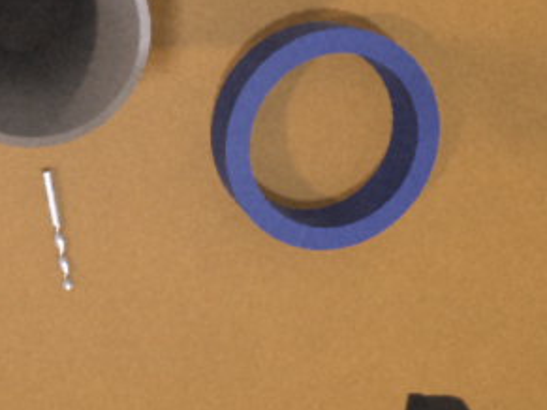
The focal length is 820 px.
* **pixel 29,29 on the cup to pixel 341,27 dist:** 12.7cm
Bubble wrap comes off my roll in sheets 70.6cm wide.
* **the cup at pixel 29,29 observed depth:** 31.1cm
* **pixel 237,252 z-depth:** 37.7cm
